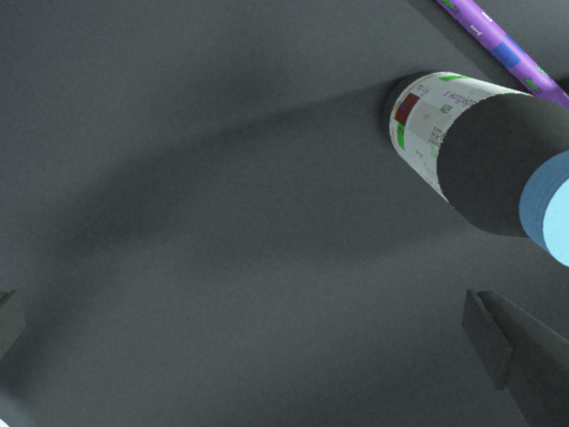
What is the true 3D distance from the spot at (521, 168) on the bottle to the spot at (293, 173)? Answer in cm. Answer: 14
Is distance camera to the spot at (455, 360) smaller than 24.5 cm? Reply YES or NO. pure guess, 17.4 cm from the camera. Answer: NO
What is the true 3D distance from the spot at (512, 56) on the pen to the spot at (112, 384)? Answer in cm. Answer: 28.8
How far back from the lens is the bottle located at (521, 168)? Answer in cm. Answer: 14.7
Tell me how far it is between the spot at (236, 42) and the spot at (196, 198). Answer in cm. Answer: 8.3
